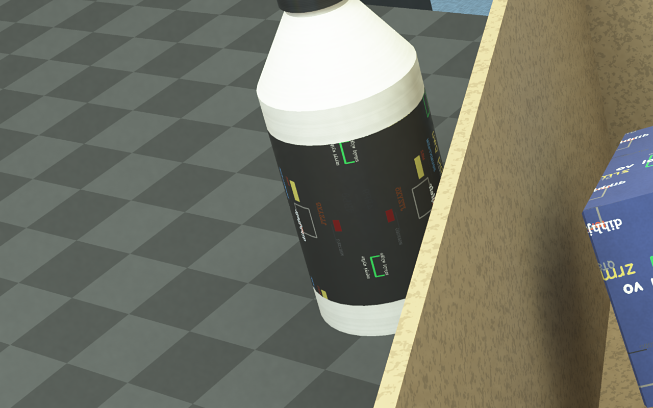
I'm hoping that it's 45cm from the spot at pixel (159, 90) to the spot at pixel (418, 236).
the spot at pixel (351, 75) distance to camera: 62.3cm
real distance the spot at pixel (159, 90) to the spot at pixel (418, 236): 32.6cm
